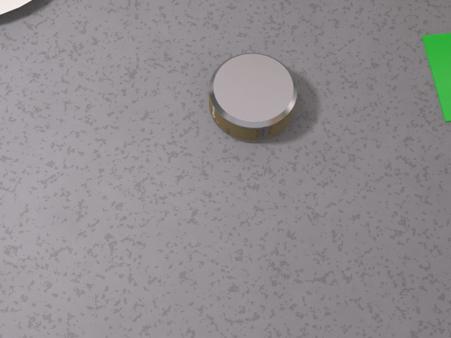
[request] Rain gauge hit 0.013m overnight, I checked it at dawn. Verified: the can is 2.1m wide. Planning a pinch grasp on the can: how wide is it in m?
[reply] About 0.084m, going by the photo. Is 2.1m a typo?
